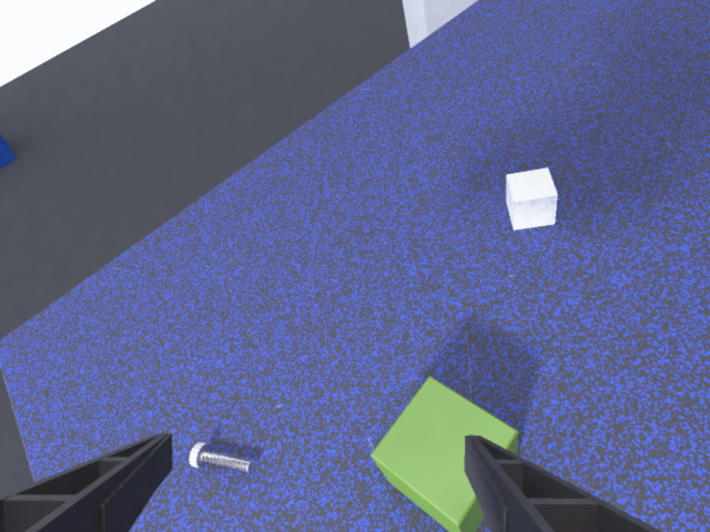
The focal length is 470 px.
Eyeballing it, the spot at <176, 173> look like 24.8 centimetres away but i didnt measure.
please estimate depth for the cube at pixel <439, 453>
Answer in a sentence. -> The distance between the lens and the cube at pixel <439, 453> is 21.7 centimetres.
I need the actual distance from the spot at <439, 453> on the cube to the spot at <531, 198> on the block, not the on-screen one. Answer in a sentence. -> From the spot at <439, 453> on the cube to the spot at <531, 198> on the block it is 19.1 centimetres.
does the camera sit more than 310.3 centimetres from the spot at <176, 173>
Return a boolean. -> False
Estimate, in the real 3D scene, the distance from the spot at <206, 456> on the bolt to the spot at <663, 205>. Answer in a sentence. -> The direct distance between the spot at <206, 456> on the bolt and the spot at <663, 205> works out to 34.7 centimetres.
